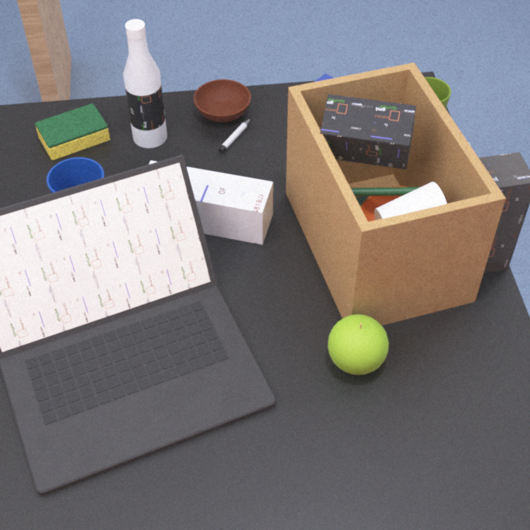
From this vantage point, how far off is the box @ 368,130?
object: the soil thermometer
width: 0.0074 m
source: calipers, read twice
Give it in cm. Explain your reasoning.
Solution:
Actual span ≈ 12.6 cm
Edge pixels: (321, 124), (412, 137)
Span in pixels = √((412 − 321)² + (137 − 124)²) = 92 px
Focal length ≈ 870 px
Distance from the camera = focal length × actual span / span in pixels = 870 × 12.6 / 92 = 119.2 cm
